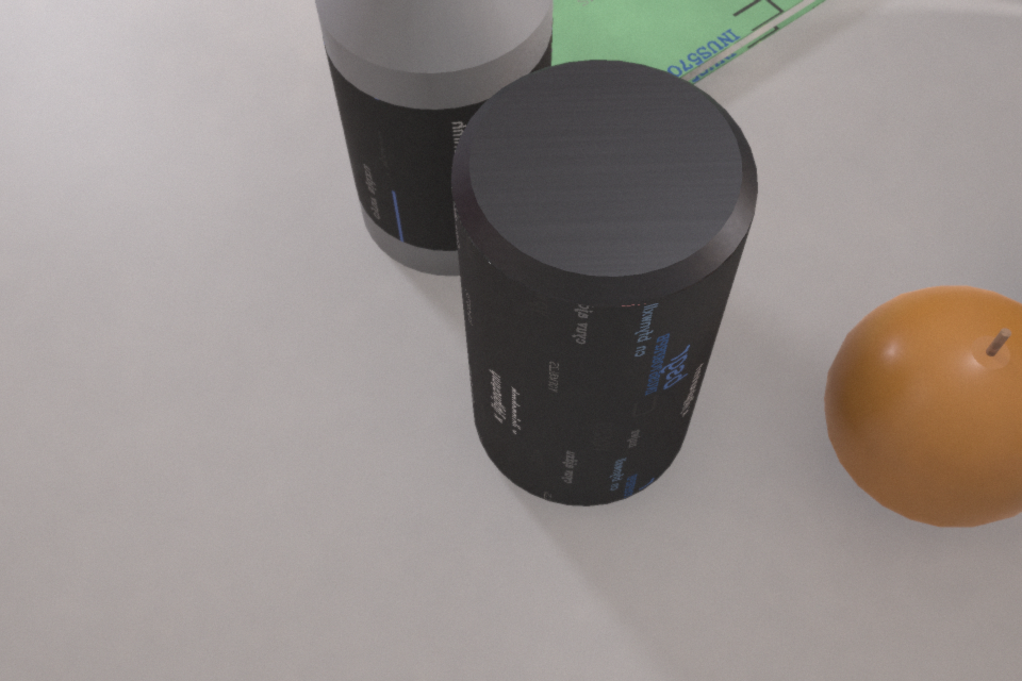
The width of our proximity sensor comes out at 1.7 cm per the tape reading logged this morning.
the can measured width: 6 cm
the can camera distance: 22 cm
